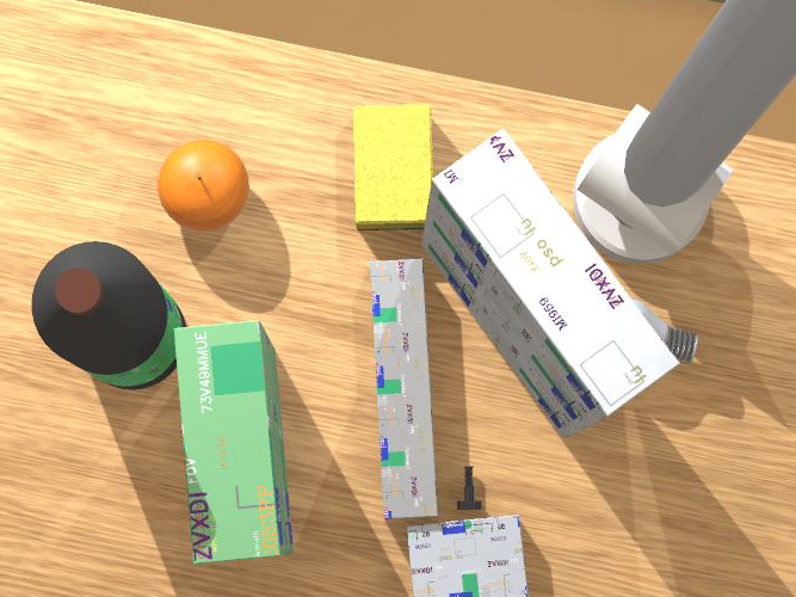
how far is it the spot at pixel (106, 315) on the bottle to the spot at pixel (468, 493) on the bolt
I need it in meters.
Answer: 0.38
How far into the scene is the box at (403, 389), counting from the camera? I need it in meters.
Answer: 1.6
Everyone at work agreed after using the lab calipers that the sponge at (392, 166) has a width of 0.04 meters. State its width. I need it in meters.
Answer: 0.04
